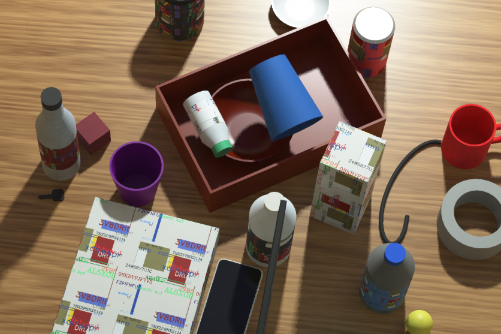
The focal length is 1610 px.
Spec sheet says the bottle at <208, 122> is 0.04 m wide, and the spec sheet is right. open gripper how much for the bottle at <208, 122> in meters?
0.04 m.
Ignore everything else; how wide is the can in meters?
0.06 m.
